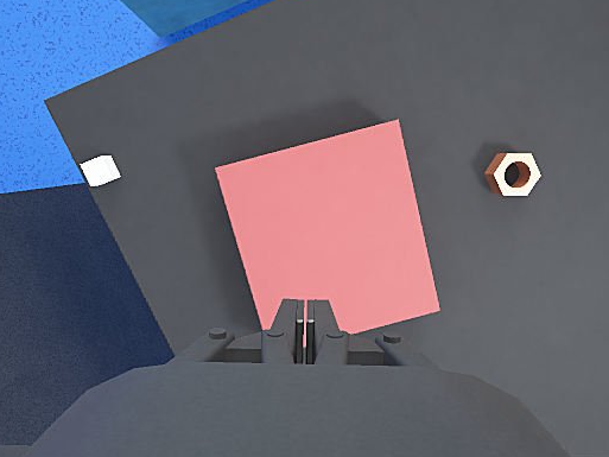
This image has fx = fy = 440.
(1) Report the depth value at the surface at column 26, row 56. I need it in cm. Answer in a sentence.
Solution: The surface at column 26, row 56 is at a depth of 122.1 centimeters.
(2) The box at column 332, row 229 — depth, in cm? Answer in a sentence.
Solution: The camera depth at the box at column 332, row 229 is 38.4 centimeters.
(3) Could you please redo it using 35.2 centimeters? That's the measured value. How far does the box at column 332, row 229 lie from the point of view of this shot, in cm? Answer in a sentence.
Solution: The z-distance from the camera to the box at column 332, row 229 is 35.2 centimeters.
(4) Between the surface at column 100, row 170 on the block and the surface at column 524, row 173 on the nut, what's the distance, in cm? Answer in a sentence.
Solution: A string stretched from the surface at column 100, row 170 on the block to the surface at column 524, row 173 on the nut would measure 35.4 centimeters.
